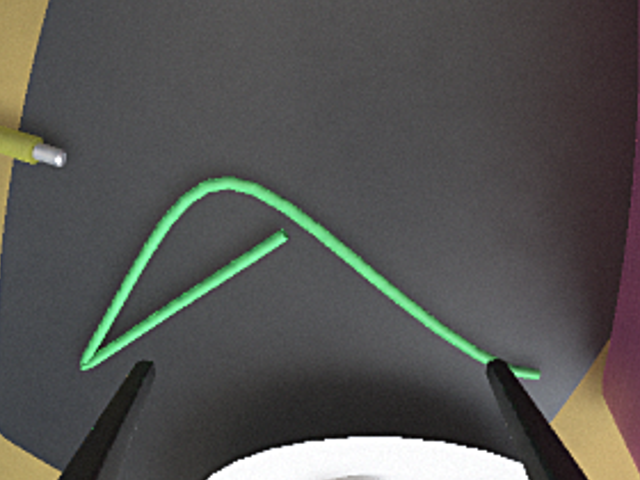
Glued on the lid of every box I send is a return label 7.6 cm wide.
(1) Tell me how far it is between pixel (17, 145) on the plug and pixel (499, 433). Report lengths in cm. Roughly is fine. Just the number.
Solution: 19
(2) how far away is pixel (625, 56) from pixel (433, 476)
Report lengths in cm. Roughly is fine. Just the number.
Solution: 15
